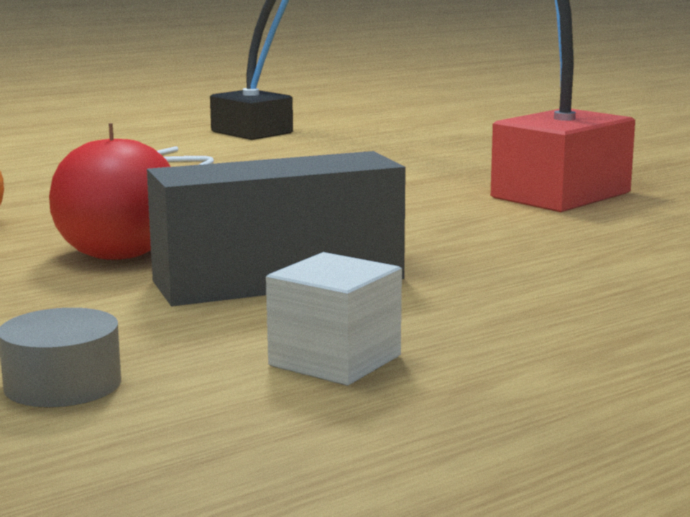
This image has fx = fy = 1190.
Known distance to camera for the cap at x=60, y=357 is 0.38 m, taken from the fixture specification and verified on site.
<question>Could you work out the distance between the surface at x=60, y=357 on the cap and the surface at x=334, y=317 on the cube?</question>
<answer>~0.09 m</answer>
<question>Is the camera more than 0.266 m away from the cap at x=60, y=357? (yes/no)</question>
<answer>yes</answer>
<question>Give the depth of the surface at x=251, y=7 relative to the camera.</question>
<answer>~1.898 m</answer>
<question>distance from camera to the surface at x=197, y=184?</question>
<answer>~0.471 m</answer>
